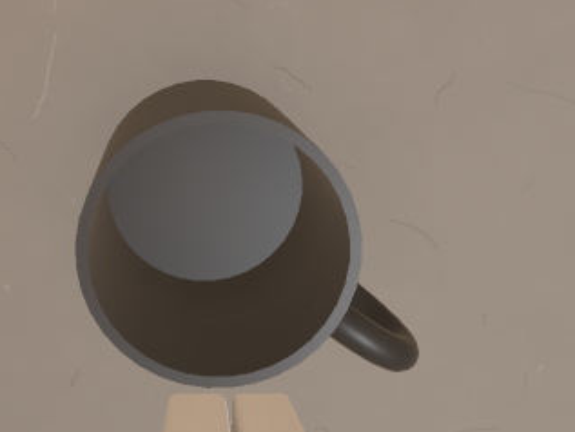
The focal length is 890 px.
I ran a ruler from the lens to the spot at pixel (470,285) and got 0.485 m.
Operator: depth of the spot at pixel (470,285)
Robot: 0.485 m.
